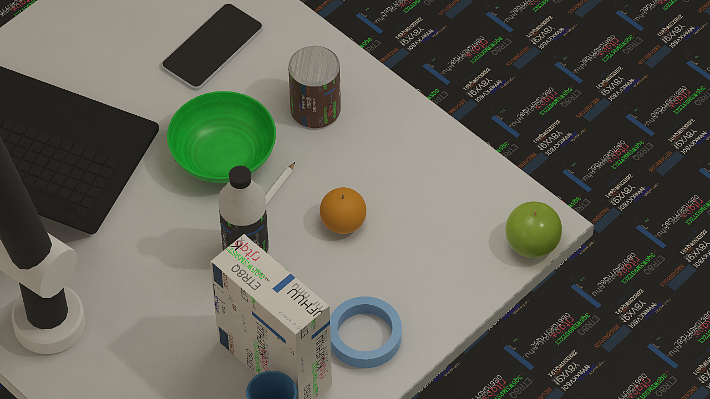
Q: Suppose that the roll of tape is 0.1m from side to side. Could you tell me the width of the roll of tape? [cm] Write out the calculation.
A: True size = 10.0 cm (given)
Answer: 10.0 cm
